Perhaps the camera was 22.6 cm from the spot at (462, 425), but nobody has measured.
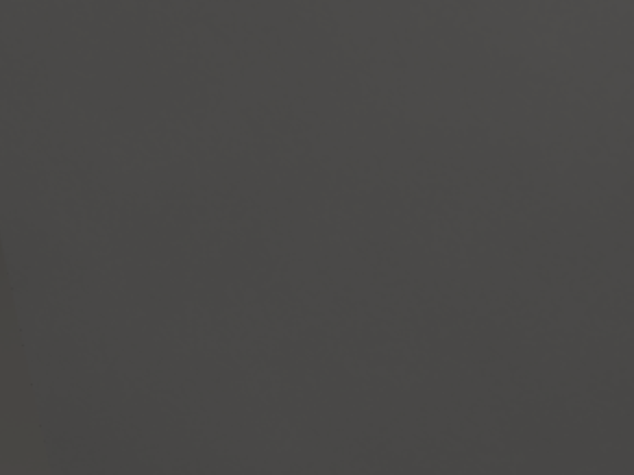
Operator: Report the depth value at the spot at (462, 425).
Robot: 21.9 cm
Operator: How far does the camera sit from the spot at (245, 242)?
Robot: 21.8 cm
